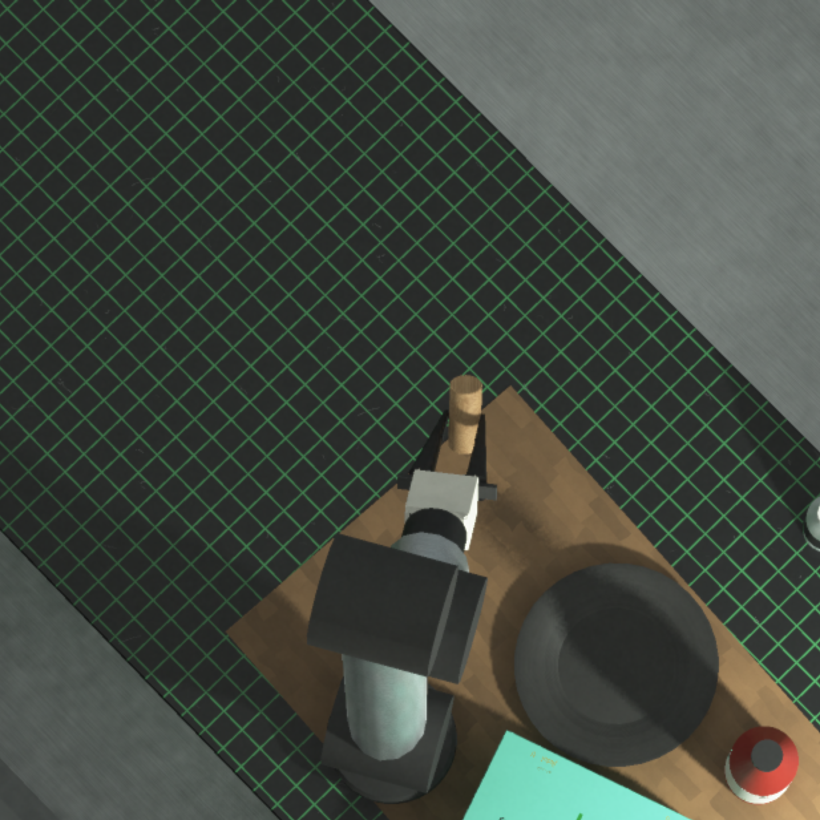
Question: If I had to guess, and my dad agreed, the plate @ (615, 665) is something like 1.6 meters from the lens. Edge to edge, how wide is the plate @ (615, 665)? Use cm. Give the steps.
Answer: Distance from the camera ≈ 393.4 cm
Opposite edges: (514, 665), (718, 665)
Span in the image = 718 − 514 = 204 px
Focal length ≈ 3950 px
Actual span = distance from the camera × span in the image / focal length = 393.4 × 204 / 3950 = 20.3 cm
